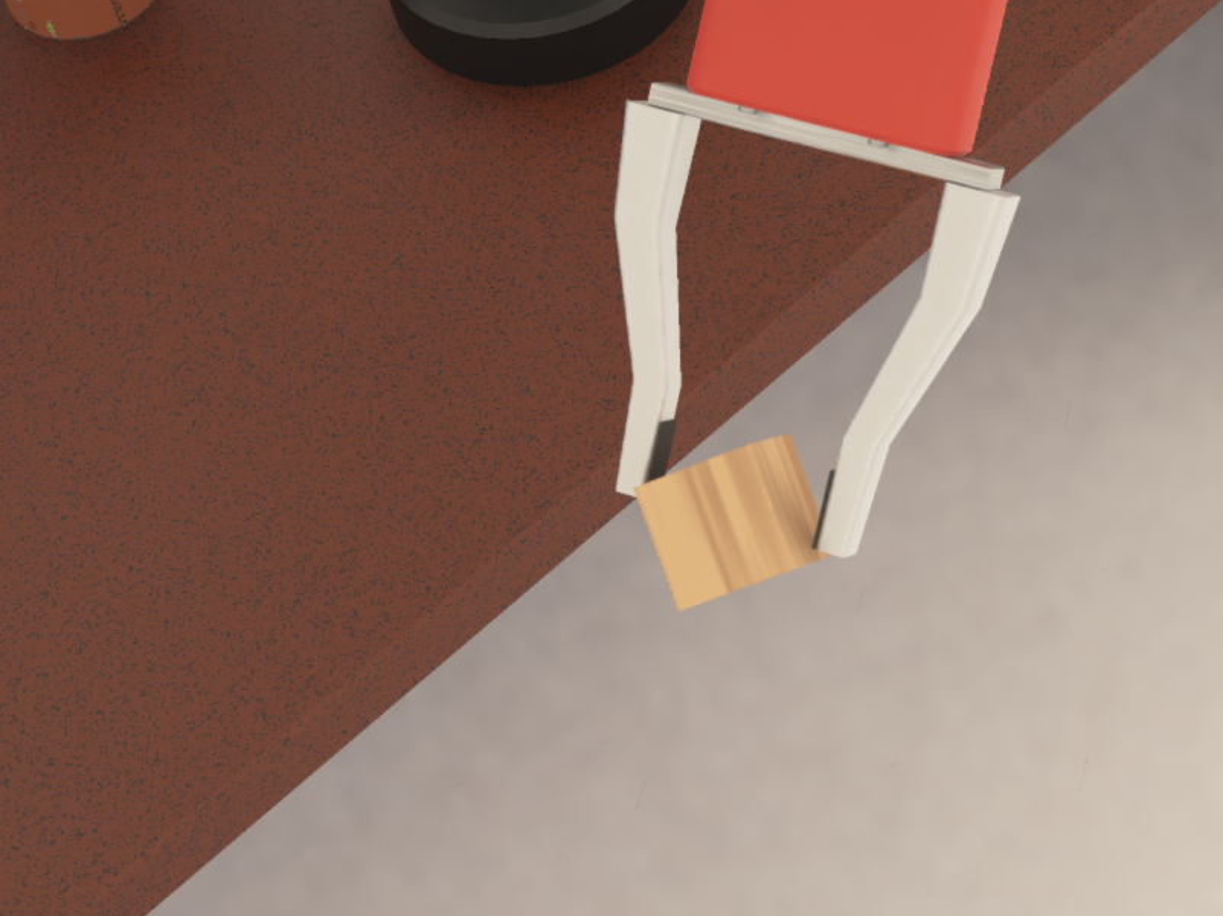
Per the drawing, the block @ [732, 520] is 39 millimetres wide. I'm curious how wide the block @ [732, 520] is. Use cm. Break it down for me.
Physical size ≈ 3.9 cm (your figure)
No estimate is needed, so the answer is 3.9 cm.
